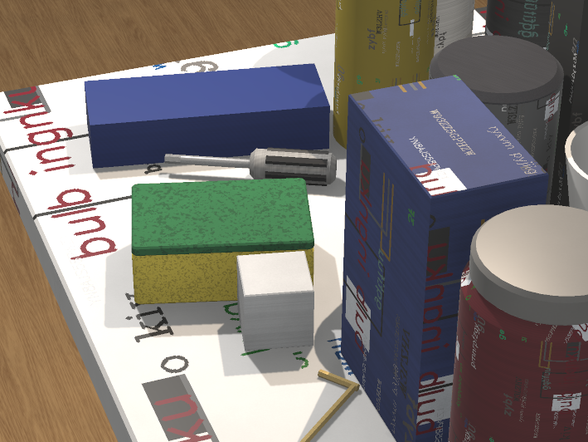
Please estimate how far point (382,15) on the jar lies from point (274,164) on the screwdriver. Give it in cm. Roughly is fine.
11cm.
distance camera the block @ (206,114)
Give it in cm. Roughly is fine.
104cm.
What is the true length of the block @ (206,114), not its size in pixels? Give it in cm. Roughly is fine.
15cm.
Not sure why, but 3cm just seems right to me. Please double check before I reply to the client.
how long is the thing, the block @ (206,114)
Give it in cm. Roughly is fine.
15cm.
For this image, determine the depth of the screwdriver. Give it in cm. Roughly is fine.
103cm.
